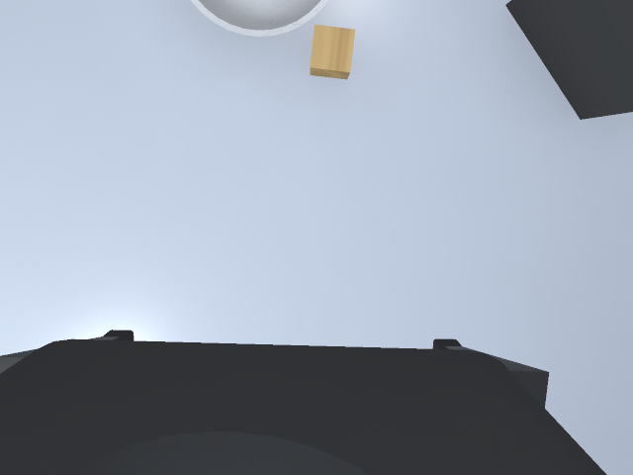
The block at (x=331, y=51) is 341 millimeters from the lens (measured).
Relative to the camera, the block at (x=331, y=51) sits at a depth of 341 millimeters.
